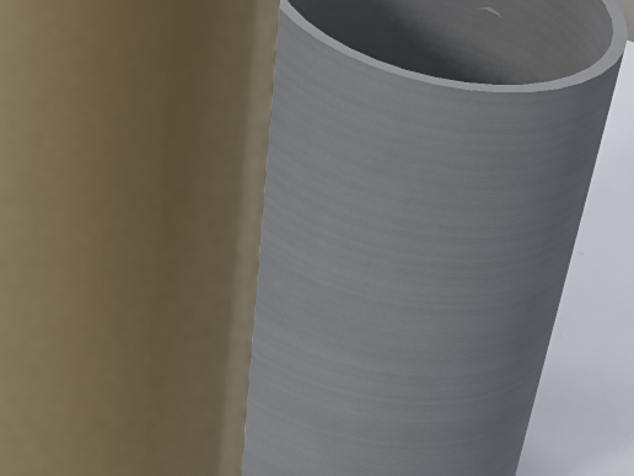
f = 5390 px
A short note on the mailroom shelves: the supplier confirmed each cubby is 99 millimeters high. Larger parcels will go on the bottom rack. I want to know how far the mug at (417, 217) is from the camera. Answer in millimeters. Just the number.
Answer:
1073
